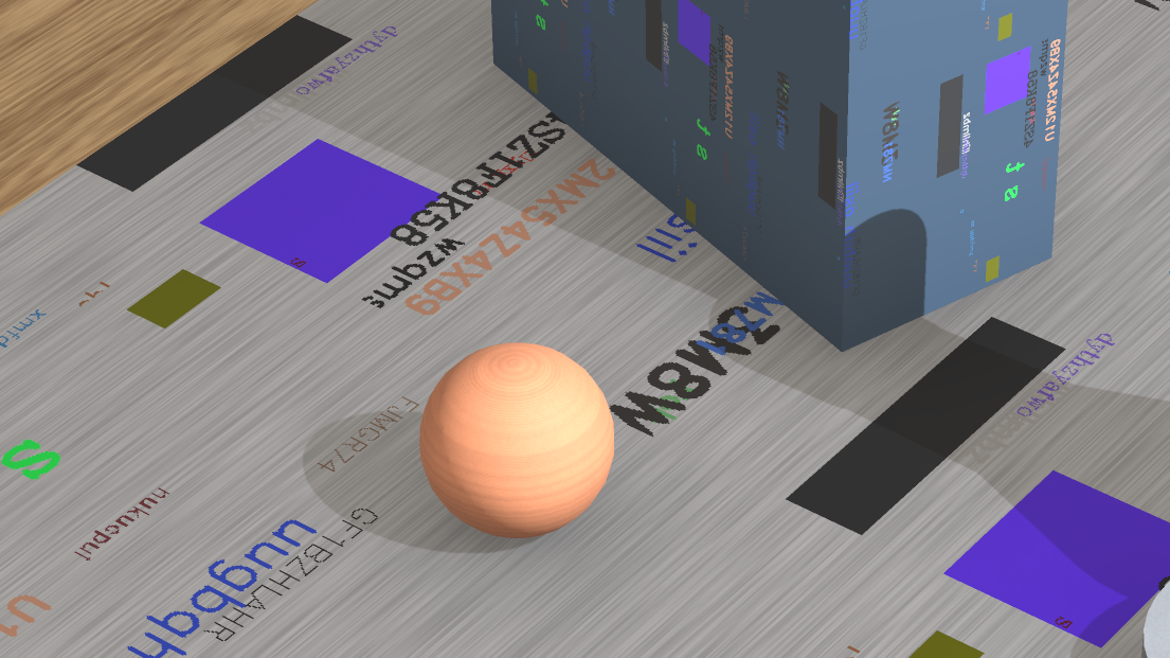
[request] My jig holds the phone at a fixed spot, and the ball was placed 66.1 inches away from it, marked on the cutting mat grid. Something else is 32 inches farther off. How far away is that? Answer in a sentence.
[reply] That would be 98.1 inches.
